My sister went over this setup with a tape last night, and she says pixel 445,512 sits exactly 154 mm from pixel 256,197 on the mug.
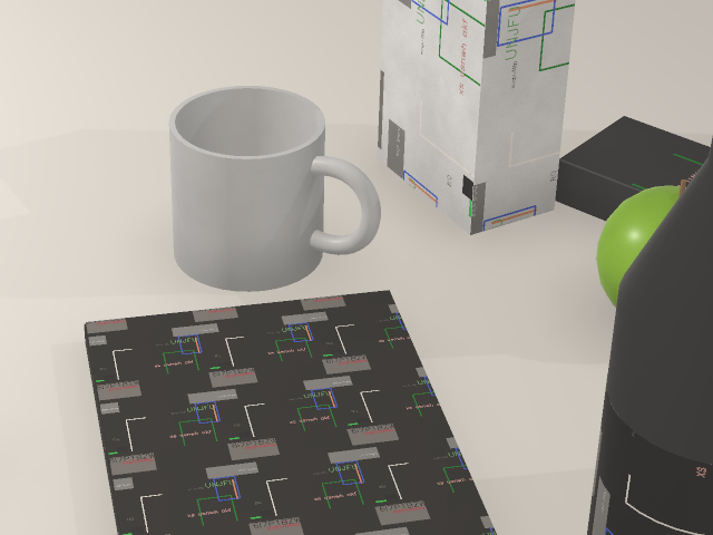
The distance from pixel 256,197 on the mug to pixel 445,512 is 154 mm.
